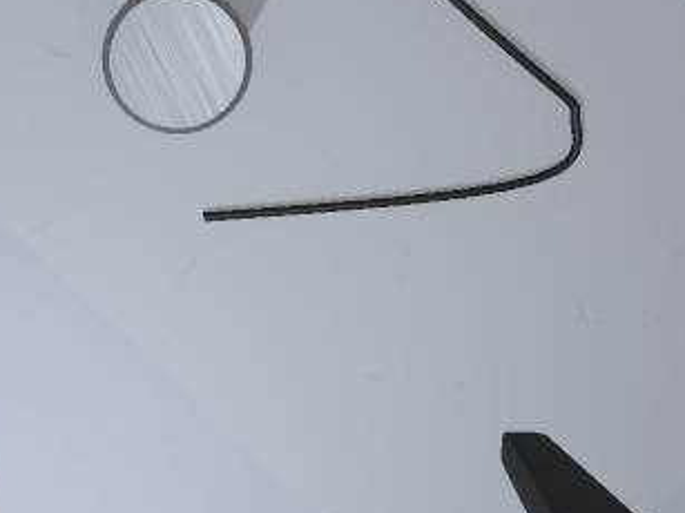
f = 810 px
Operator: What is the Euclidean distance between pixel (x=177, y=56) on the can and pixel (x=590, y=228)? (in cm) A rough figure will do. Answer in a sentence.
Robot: The segment joining pixel (x=177, y=56) on the can and pixel (x=590, y=228) has a length of 33 centimetres.
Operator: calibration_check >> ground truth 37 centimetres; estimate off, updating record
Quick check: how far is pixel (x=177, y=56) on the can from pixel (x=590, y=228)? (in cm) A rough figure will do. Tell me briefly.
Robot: Straight-line distance, pixel (x=177, y=56) on the can to pixel (x=590, y=228): 37 centimetres.
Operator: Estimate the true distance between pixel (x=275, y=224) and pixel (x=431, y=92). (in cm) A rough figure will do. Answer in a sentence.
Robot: The straight-line distance between pixel (x=275, y=224) and pixel (x=431, y=92) is 15 centimetres.
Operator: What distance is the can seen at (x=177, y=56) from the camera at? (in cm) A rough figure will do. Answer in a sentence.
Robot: Measured from the camera, the can seen at (x=177, y=56) is 43 centimetres away.
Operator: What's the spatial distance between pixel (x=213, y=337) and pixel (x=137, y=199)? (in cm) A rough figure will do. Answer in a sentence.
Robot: Pixel (x=213, y=337) and pixel (x=137, y=199) are 13 centimetres apart.
